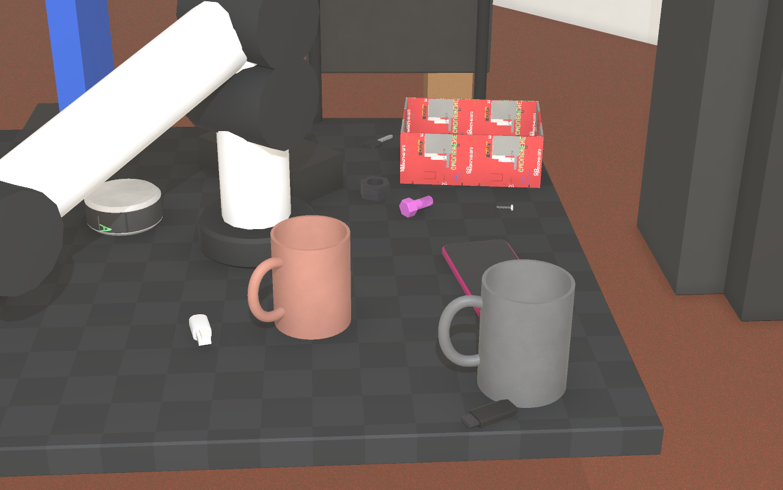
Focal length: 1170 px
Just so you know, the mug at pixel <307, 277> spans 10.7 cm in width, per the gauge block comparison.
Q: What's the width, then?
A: The true width of the mug at pixel <307, 277> is 10.7 cm.
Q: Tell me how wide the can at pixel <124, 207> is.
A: The can at pixel <124, 207> measures 9.3 cm across.
